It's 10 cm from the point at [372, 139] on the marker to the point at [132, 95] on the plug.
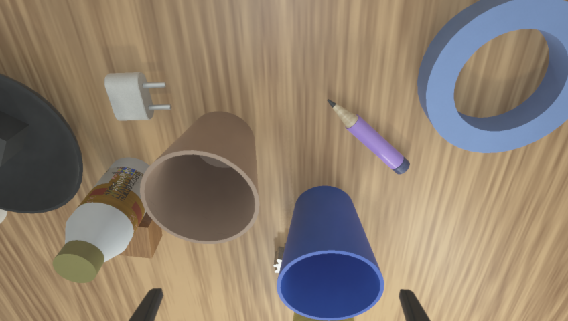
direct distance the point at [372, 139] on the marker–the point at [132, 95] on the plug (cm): 10
